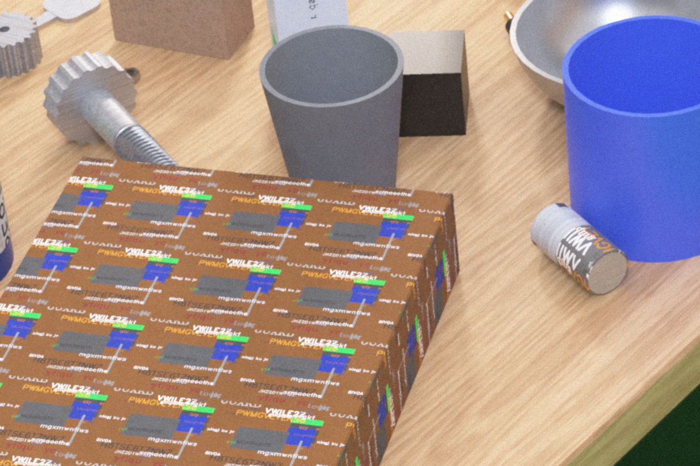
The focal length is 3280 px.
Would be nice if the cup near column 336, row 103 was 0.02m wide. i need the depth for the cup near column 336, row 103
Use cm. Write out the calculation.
Real span ~ 6.8 cm
Edge pixels: (266, 99), (400, 108)
Span in the image = sqrt((400 - 266)**2 + (108 - 99)**2) = 134 px
Distance = focal length * real span / span in the image = 3280 * 6.8 / 134 = 166.4 cm
